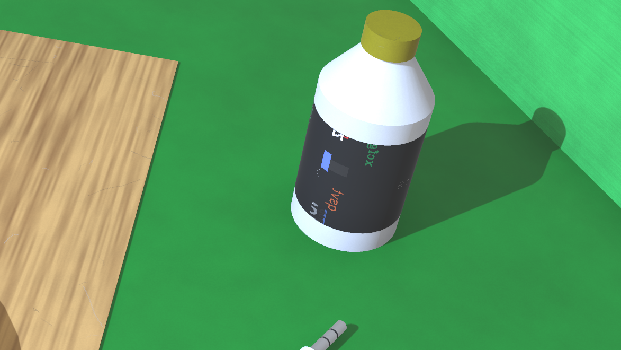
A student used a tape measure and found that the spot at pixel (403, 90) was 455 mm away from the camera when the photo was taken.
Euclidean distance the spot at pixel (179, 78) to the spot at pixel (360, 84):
165 mm
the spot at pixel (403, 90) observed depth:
455 mm
